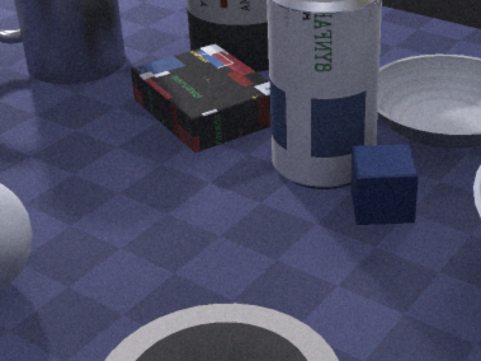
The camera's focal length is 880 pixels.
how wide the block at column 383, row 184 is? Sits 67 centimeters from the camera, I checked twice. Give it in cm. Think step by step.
Depth = 67.0 cm, as given
Edges: (351, 185), (416, 183)
Size in the image = sqrt((416 - 351)^2 + (185 - 183)^2) = 65 px
Physical size = depth * size in the image / focal length = 67.0 * 65 / 880 = 4.9 cm
